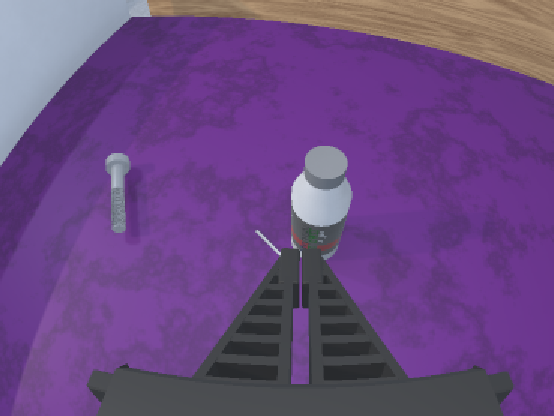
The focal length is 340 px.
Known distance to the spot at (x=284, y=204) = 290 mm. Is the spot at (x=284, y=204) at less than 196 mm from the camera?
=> Nope.
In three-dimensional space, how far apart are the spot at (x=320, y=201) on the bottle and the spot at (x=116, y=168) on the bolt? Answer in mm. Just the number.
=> 206
